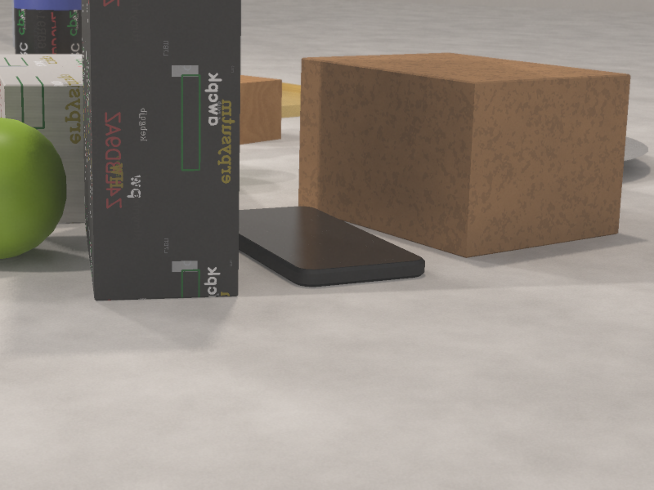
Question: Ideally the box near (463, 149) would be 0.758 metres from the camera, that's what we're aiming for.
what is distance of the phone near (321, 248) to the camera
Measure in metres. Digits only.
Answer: 0.624

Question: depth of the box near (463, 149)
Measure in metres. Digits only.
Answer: 0.638

